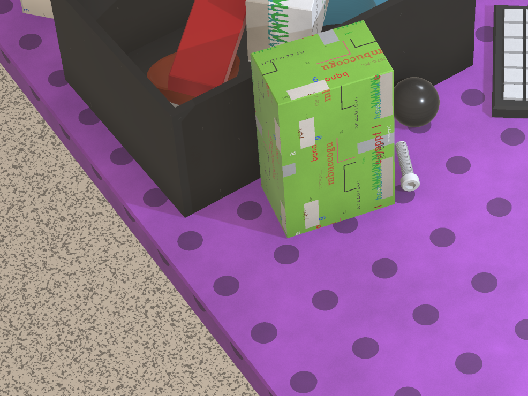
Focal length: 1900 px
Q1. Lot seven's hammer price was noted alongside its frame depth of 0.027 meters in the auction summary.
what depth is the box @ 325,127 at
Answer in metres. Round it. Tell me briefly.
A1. It's 1.5 meters away.

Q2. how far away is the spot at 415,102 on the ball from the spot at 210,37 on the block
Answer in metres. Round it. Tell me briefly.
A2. About 0.2 meters apart.

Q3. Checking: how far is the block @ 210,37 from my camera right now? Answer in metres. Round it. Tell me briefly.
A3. The depth is 1.6 meters.

